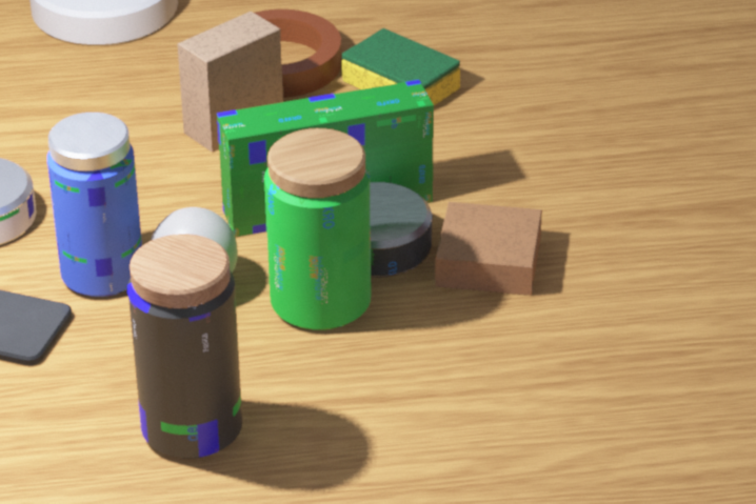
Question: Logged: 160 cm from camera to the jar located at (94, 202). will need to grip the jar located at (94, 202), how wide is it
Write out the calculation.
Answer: Depth: about 160.0 cm (from the question)
Endpoints: (52, 208), (137, 200)
Apparent size = sqrt((137 - 52)^2 + (208 - 200)^2) = 85 px
Focal length: about 2190 px
Actual size = depth * apparent size / focal length = 160.0 * 85 / 2190 = 6.2 cm
